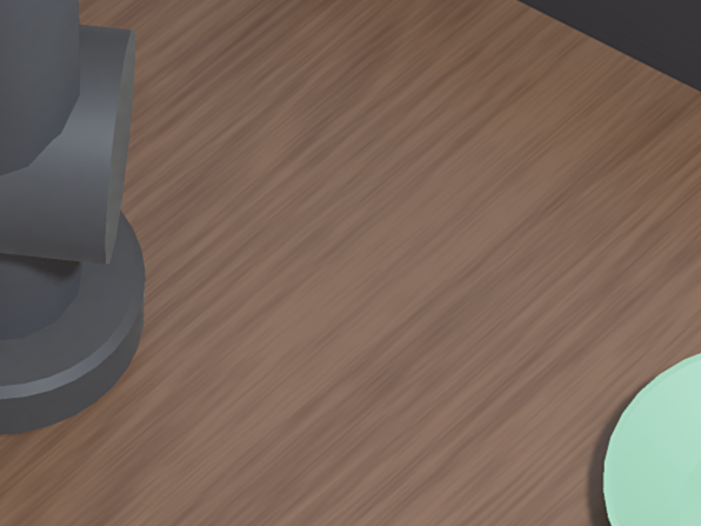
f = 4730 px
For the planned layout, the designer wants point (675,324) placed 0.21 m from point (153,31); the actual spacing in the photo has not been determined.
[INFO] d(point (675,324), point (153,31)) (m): 0.28
